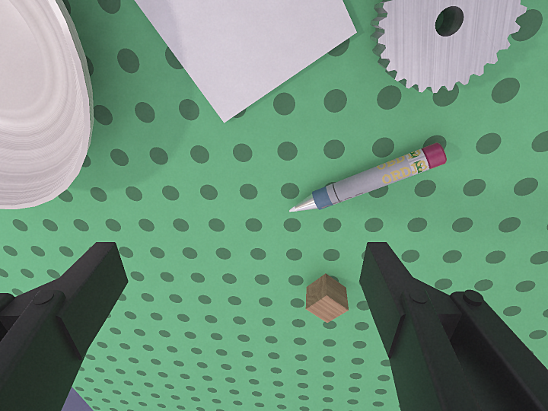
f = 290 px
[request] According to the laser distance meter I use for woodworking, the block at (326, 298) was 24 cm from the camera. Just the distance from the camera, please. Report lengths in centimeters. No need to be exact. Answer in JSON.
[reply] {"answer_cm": 24}
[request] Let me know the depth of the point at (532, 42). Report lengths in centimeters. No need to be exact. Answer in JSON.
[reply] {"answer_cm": 15}
